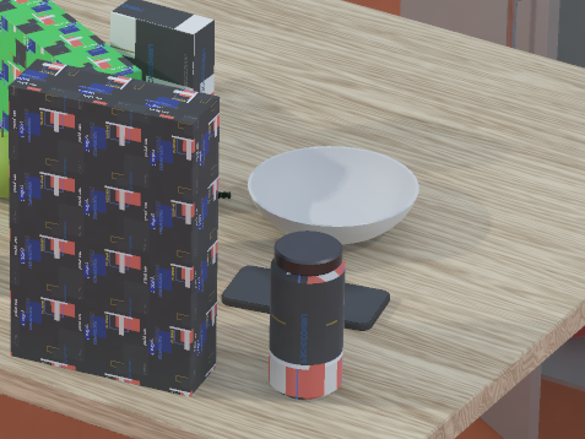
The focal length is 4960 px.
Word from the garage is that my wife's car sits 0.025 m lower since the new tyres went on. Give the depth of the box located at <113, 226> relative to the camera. 4.48 m
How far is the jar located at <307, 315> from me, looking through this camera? 4.48 m
